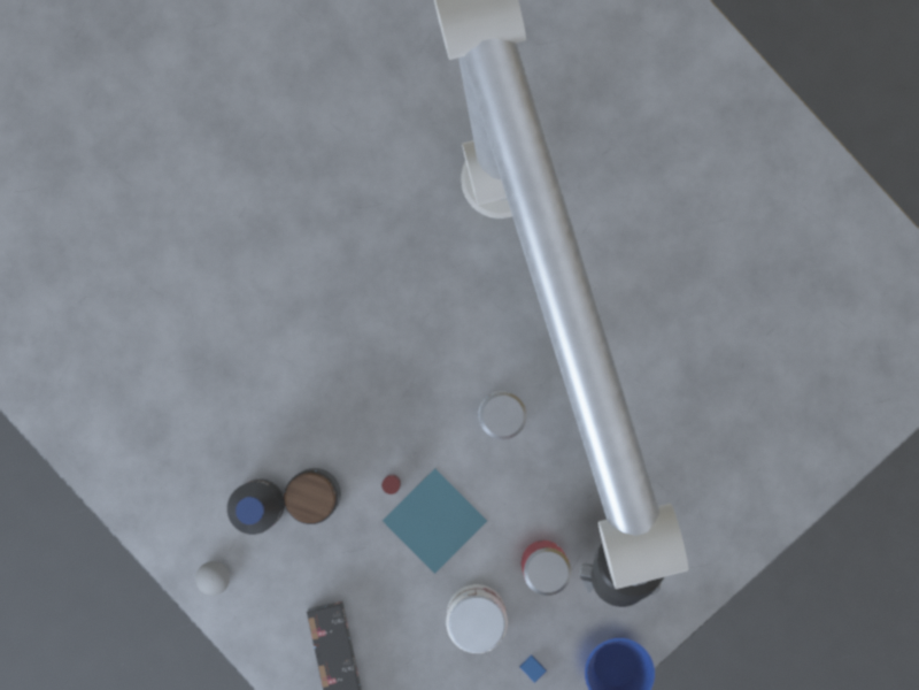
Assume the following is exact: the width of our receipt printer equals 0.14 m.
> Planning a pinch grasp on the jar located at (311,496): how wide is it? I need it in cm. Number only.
6
